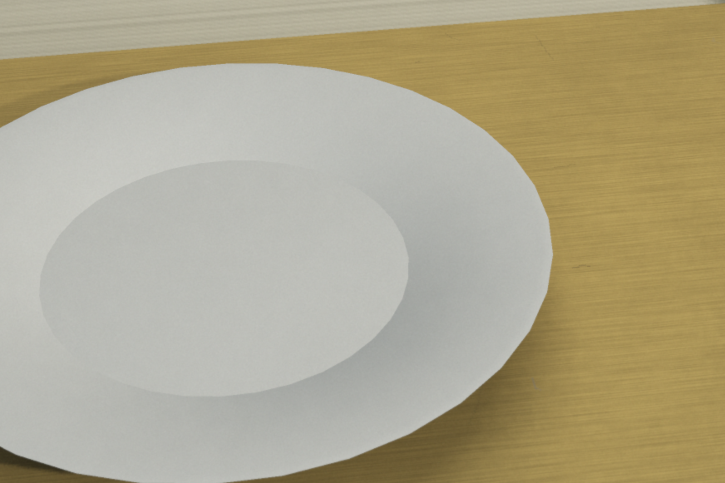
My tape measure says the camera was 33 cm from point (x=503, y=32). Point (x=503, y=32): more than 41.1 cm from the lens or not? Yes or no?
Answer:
no
